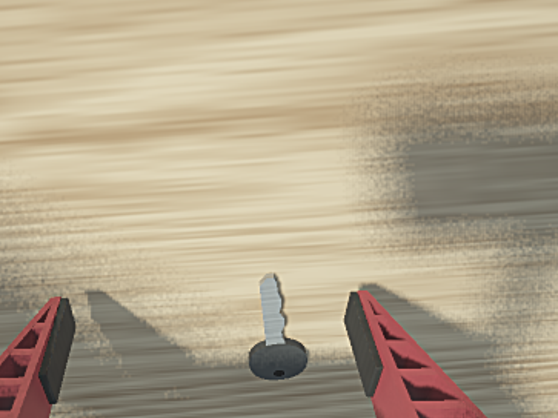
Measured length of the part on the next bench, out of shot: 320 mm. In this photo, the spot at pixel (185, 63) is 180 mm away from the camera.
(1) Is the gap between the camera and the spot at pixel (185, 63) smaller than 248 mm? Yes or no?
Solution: yes
